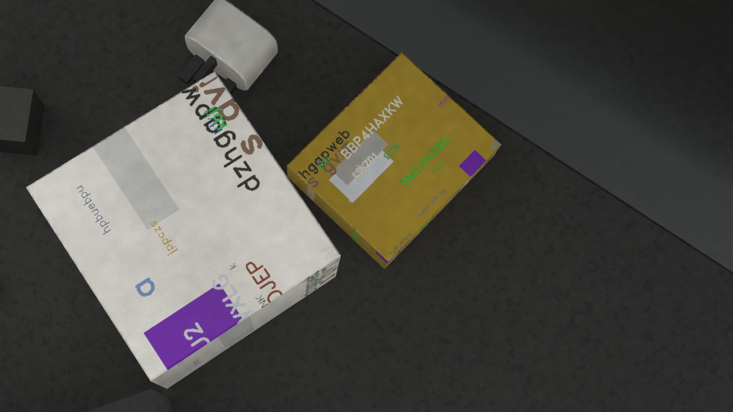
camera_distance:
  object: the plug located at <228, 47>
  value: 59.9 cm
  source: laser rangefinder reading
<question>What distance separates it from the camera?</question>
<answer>59.9 cm from the camera.</answer>
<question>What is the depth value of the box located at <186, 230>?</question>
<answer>It's 53.8 cm away.</answer>
